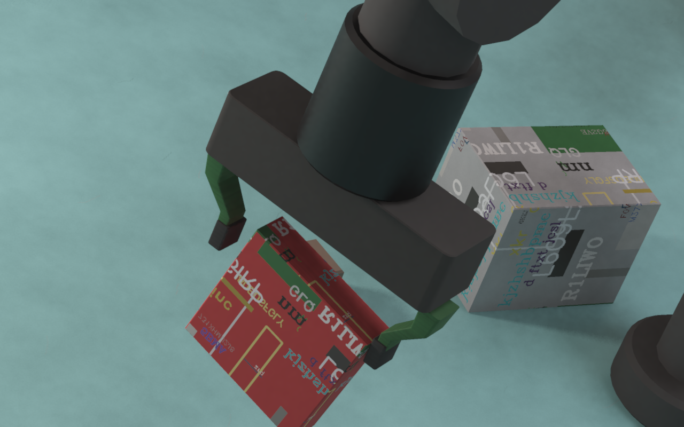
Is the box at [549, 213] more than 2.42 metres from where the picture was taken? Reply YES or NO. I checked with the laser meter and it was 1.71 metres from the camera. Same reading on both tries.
NO.

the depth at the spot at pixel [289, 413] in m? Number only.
1.36

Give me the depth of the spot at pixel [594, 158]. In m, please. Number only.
1.77

